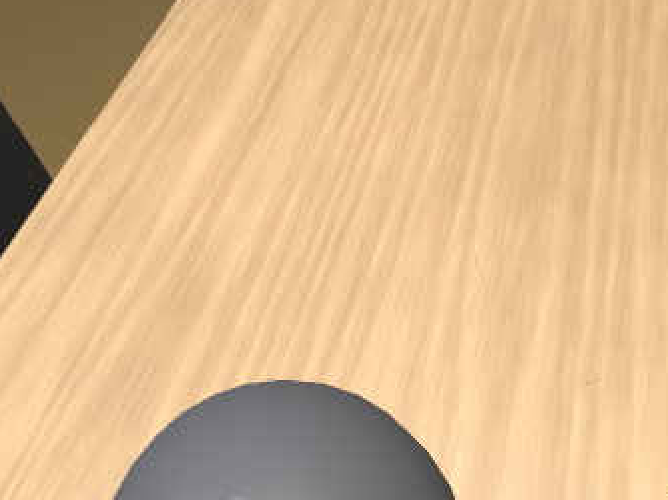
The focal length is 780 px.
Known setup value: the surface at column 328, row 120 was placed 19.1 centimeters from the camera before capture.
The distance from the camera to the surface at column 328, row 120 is 19.1 centimeters.
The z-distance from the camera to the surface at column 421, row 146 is 18.1 centimeters.
